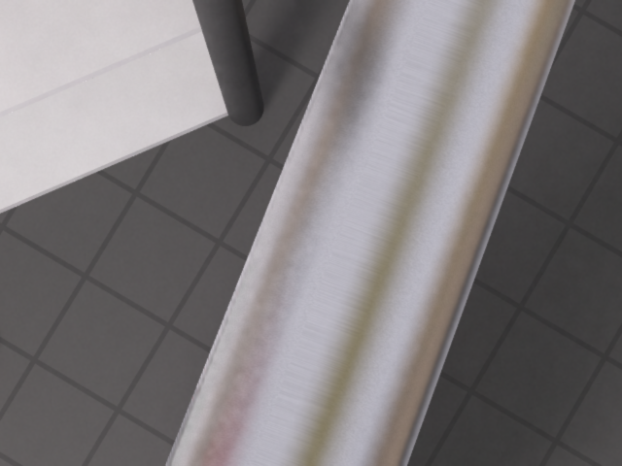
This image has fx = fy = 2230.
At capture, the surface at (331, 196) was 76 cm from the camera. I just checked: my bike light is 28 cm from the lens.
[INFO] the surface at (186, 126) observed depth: 117 cm.
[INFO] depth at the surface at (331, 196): 76 cm.
